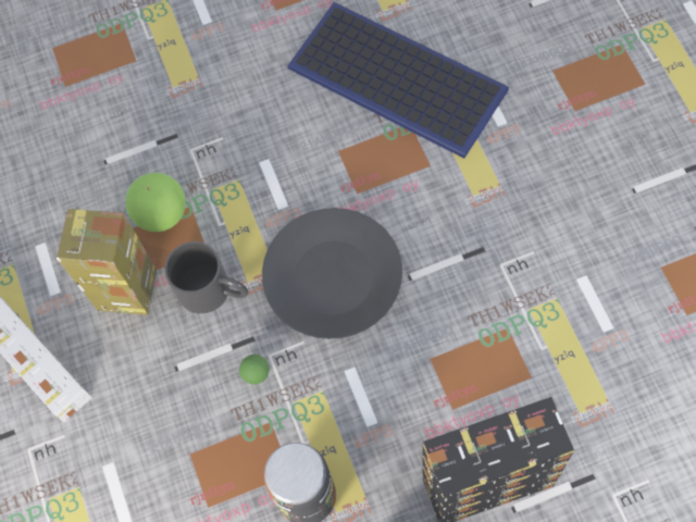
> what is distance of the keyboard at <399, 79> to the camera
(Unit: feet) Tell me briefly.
The depth at the keyboard at <399, 79> is 5.3 ft.
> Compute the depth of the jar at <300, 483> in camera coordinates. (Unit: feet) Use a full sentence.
Along the camera's viewing axis, the jar at <300, 483> is 4.2 ft out.
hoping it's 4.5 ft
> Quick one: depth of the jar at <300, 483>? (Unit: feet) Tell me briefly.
The jar at <300, 483> is at a depth of 4.2 ft.
